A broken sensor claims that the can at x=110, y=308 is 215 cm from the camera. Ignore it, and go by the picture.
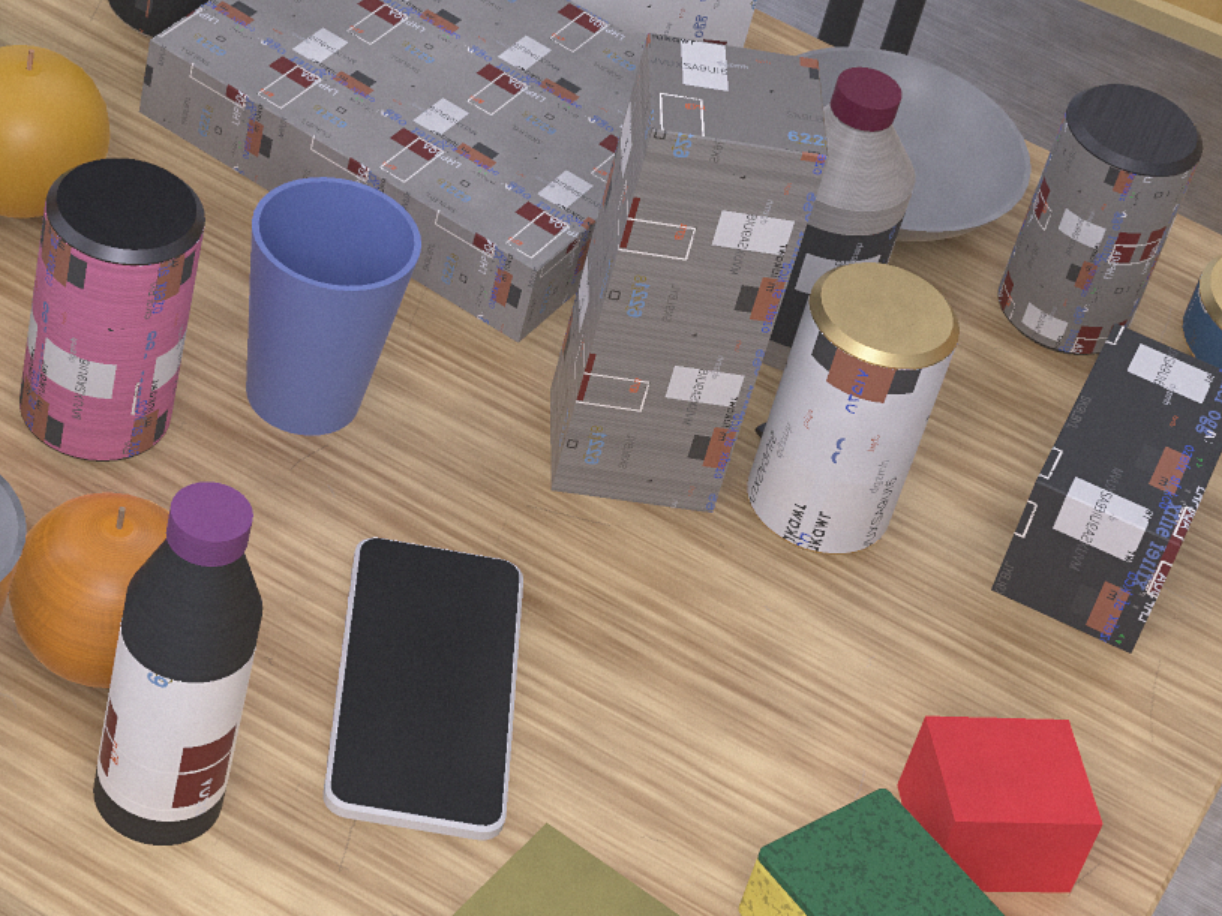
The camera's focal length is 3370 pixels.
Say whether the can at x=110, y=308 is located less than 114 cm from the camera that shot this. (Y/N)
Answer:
N
